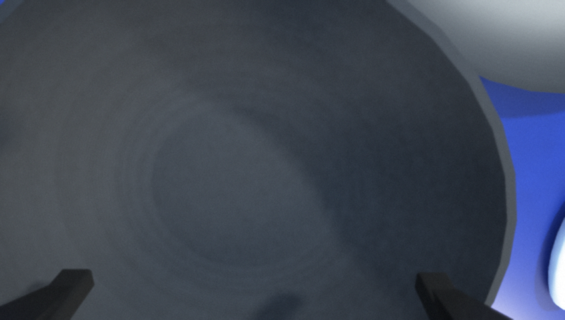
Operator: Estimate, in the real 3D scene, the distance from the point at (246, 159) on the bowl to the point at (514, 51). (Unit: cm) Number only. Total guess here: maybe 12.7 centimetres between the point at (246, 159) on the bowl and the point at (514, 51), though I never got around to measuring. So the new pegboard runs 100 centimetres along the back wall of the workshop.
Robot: 10.9
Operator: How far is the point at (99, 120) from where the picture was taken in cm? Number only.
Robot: 14.7
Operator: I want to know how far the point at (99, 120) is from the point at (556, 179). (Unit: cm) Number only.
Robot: 19.6
